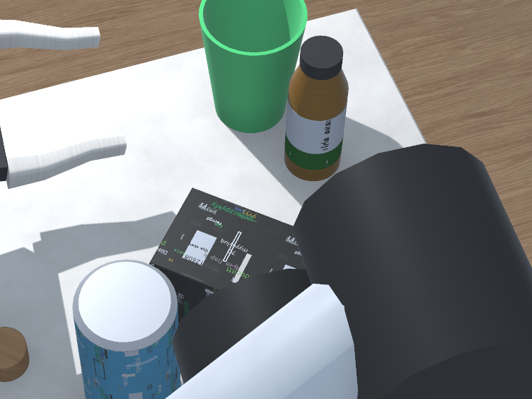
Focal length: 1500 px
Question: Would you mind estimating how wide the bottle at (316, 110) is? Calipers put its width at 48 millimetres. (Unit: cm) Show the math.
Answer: Real size ≈ 4.8 cm (as stated)
So the width is 4.8 cm.
